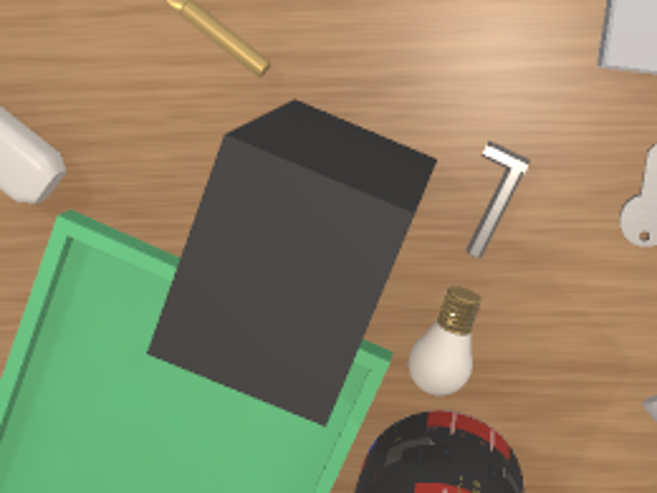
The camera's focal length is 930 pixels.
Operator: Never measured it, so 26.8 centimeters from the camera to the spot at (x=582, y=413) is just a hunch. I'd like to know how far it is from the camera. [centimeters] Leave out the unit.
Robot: 36.1
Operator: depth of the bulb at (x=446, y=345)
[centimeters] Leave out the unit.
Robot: 34.2
